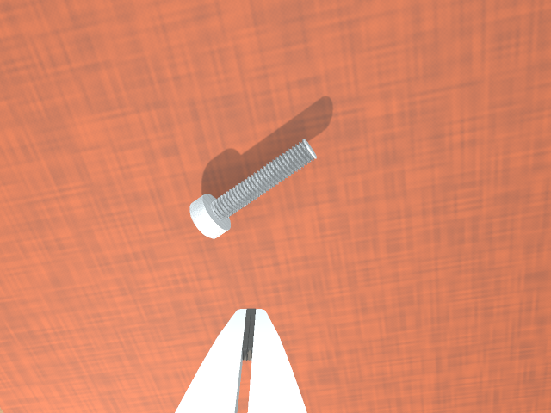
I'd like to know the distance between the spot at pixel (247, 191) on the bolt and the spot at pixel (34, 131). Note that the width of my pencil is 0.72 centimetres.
15.4 centimetres
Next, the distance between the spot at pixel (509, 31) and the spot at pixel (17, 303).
41.9 centimetres
